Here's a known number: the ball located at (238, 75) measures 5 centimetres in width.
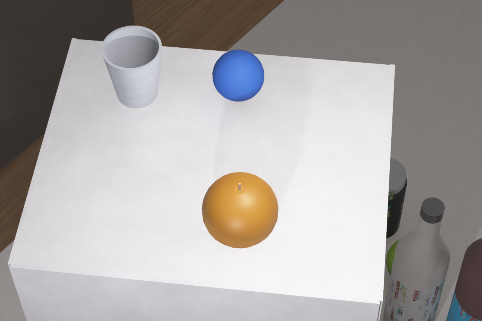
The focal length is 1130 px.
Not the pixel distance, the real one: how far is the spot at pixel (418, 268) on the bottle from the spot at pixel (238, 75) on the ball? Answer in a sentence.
Between the spot at pixel (418, 268) on the bottle and the spot at pixel (238, 75) on the ball, the distance is 41 centimetres.
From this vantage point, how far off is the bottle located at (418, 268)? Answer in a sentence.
Measured from the camera, the bottle located at (418, 268) is 136 centimetres away.
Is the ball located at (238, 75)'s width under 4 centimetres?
no
